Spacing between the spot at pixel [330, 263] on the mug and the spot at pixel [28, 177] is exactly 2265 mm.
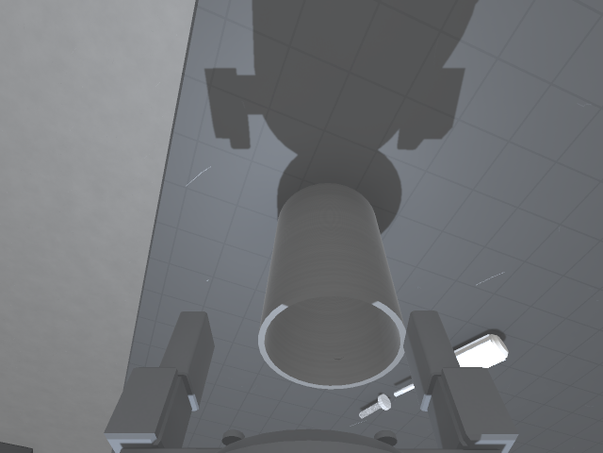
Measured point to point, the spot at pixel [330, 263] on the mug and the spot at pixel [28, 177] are 2265 mm apart.
